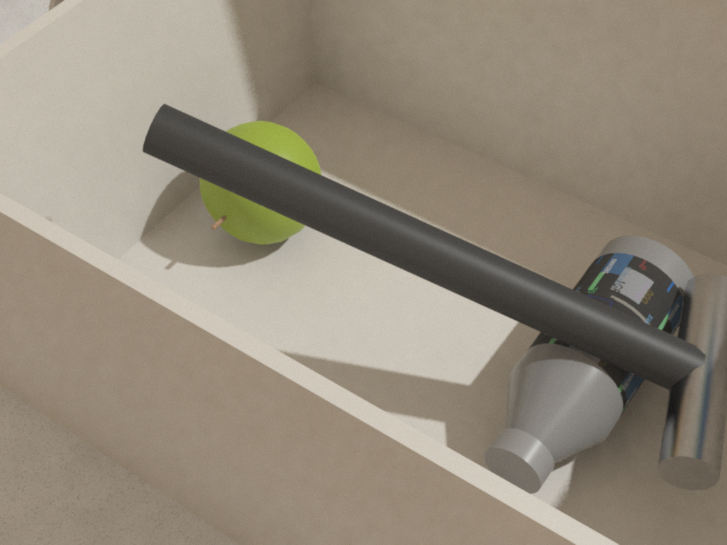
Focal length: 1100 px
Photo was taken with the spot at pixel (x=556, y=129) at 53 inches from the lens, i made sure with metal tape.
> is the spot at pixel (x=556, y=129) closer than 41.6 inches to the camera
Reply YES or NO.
NO
